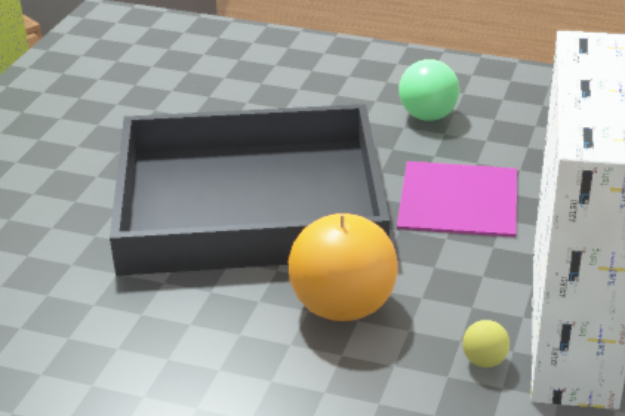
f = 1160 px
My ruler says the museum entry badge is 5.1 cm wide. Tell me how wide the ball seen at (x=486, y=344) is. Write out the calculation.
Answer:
Depth: about 81.3 cm
Edge pixels: (462, 343), (508, 343)
Size in the image = 508 - 462 = 46 px
Actual size = depth * size in the image / focal length = 81.3 * 46 / 1160 = 3.2 cm
